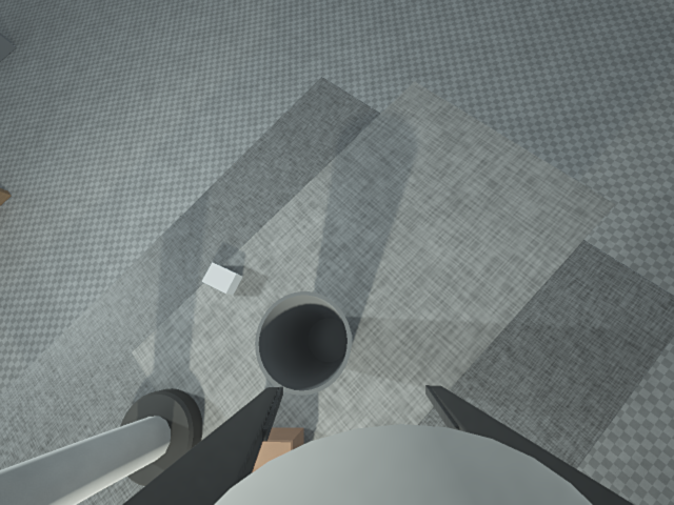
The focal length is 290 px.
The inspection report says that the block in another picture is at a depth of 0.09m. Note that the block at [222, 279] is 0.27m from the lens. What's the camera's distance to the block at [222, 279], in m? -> 0.27m
